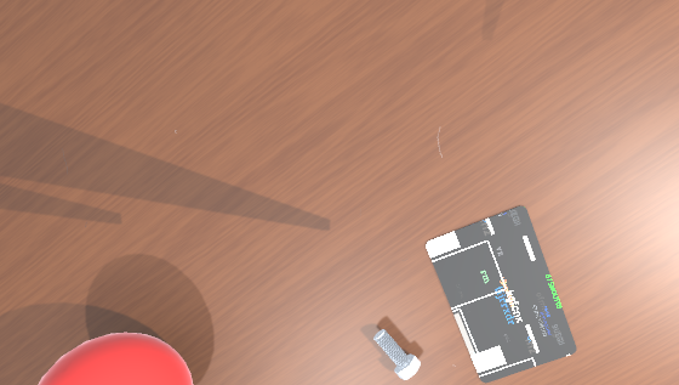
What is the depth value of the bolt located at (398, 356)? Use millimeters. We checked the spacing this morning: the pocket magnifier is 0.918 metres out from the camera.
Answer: 229 millimeters
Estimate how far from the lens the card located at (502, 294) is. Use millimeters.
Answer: 222 millimeters
